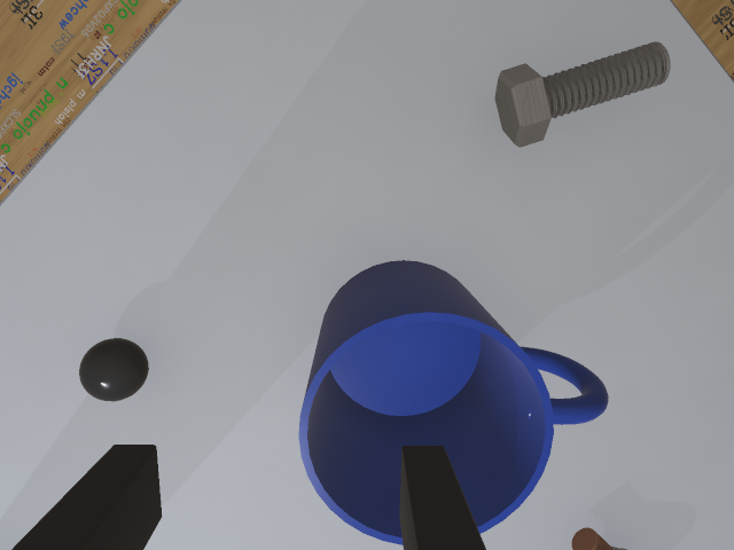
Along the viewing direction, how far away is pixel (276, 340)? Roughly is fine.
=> 28 cm
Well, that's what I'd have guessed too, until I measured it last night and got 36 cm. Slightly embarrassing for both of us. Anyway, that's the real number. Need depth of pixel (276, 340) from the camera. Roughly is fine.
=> 36 cm
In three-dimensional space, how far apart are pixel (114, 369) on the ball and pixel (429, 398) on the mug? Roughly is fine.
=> 21 cm
